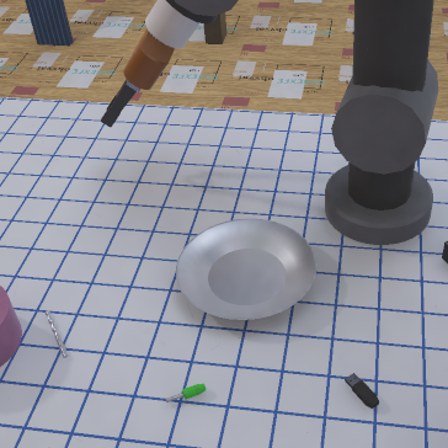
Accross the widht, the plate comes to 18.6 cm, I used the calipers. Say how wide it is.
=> 18.6 cm
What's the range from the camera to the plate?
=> Around 92.9 cm
